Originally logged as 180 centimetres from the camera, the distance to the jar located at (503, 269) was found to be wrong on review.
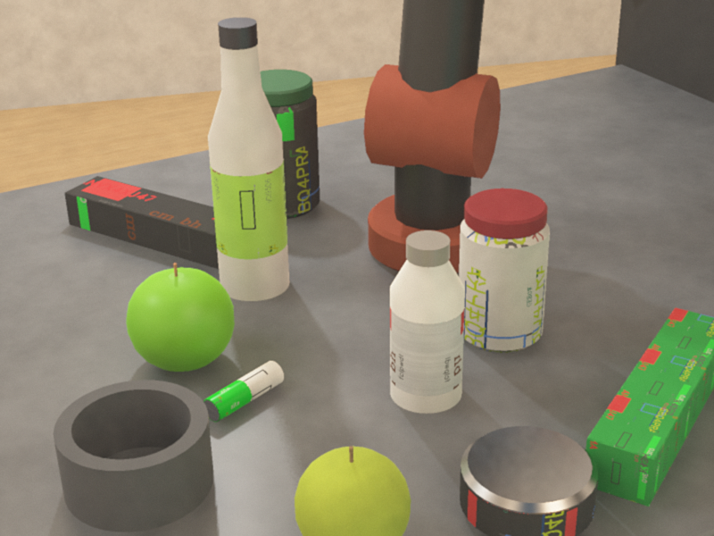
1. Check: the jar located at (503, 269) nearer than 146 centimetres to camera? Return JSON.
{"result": true}
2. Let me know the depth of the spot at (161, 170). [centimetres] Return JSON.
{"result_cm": 121.4}
